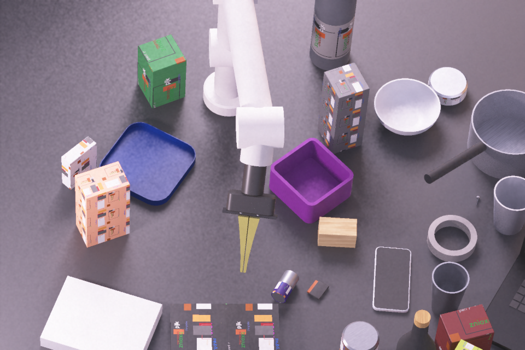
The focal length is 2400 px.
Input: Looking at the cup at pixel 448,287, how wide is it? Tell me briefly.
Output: roughly 0.07 metres
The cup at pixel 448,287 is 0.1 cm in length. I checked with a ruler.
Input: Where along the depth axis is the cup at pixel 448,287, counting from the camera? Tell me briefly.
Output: Approximately 4.86 metres.
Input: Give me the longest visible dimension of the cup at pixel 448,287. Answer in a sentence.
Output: About 0.1 metres, going by the photo. Is 0.1 cm a typo?
